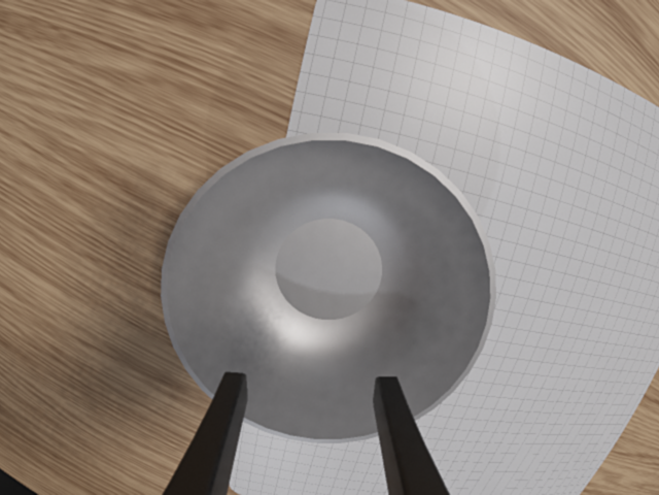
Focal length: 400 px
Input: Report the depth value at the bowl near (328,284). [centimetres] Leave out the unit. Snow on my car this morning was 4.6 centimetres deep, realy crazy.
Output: 23.8
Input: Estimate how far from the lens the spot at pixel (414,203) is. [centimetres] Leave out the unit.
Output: 20.5
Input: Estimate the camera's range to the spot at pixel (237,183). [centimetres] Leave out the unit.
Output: 18.6
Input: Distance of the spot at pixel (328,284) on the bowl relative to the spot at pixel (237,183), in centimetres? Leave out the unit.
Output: 8.5
